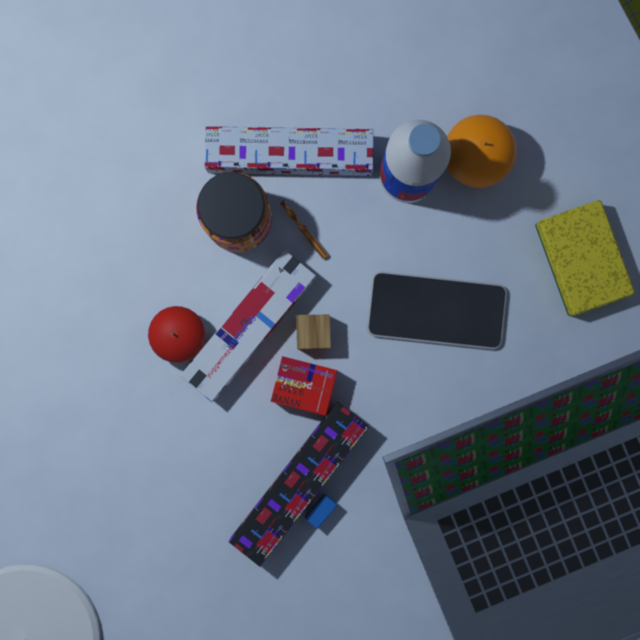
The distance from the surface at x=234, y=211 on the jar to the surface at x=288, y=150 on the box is 121 millimeters.
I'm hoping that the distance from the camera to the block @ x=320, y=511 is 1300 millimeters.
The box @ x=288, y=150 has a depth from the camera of 1193 millimeters.
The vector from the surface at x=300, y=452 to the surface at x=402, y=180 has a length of 317 millimeters.
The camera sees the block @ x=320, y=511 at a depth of 1191 millimeters.
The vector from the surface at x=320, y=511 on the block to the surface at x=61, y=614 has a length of 310 millimeters.
